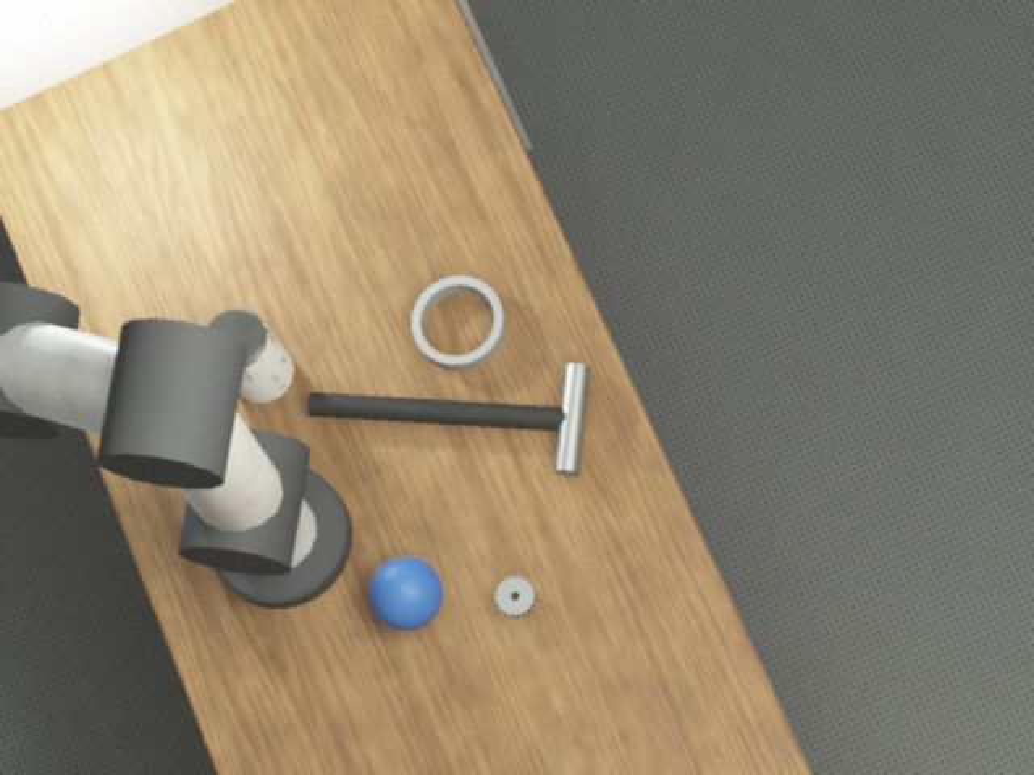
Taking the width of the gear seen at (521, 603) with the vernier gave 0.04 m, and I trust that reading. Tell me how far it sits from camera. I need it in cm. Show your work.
Actual size = 4.0 cm (as stated)
Opposite edges: (498, 586), (532, 608)
Apparent size = sqrt((532 - 498)^2 + (608 - 586)^2) = 40 px
Focal length: about 3030 px
Depth = focal length * actual size / apparent size = 3030 * 4.0 / 40 = 303.0 cm
